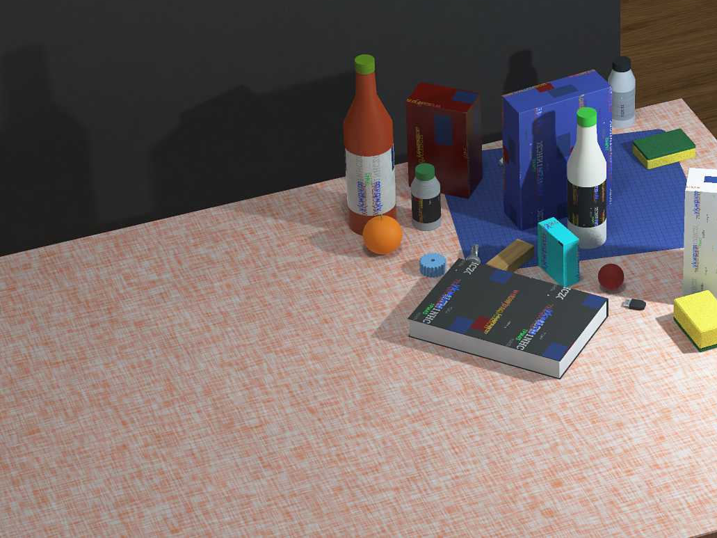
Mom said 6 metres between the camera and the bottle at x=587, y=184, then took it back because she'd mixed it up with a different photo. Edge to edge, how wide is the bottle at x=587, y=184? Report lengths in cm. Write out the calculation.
Depth ~ 466.9 cm
Edge pixels: (567, 178), (606, 178)
Span in the image = 606 - 567 = 39 px
Focal length ~ 3060 px
Real span = depth * span in the image / focal length = 466.9 * 39 / 3060 = 6.0 cm
